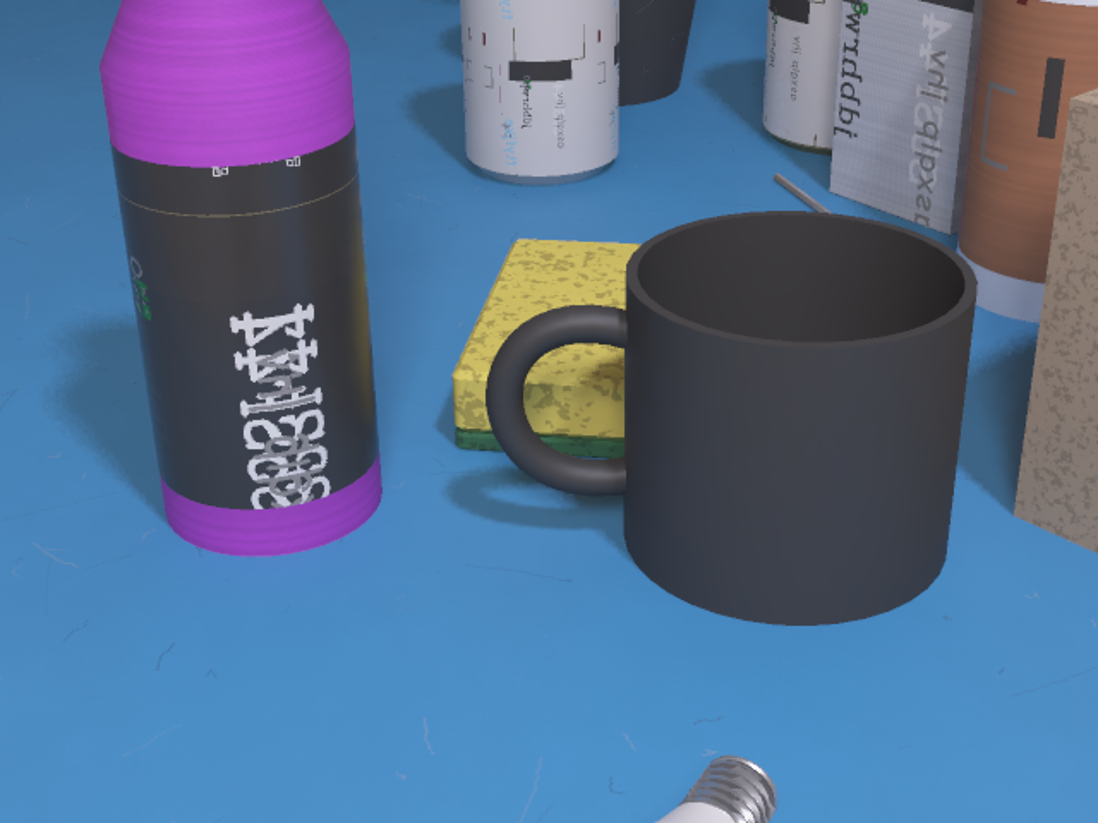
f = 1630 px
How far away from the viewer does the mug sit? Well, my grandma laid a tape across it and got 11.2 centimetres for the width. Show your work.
Physical size ≈ 11.2 cm (given)
Opposite edges: (488, 382), (960, 437)
Size in pixels = √((960 - 488)² + (437 - 382)²) = 475 px
Depth = focal length × physical size / size in pixels = 1630 × 11.2 / 475 = 38.4 cm
